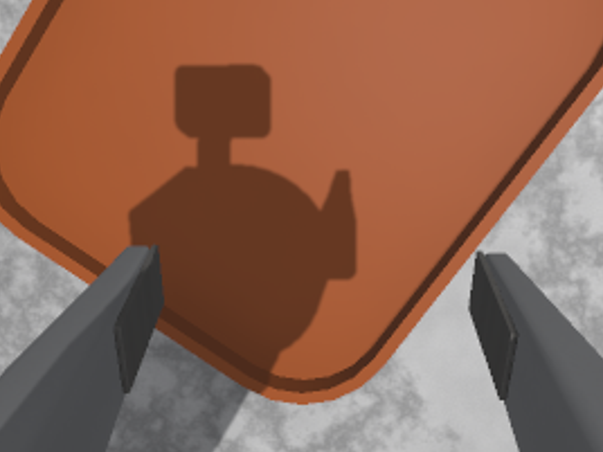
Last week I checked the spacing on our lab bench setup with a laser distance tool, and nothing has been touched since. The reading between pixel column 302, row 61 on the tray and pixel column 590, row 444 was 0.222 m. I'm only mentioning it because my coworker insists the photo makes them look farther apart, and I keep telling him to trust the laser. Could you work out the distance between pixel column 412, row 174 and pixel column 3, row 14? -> Approx. 0.186 m.
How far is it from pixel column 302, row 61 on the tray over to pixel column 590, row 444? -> 0.222 m.
